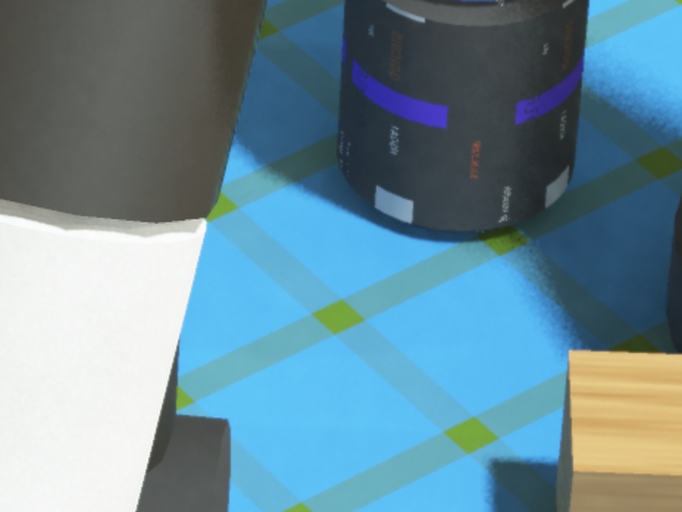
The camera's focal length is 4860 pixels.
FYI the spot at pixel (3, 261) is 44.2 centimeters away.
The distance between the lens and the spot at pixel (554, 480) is 96 centimeters.
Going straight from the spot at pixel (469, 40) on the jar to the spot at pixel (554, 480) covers 9 centimeters.
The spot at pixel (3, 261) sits 44.2 centimeters from the camera.
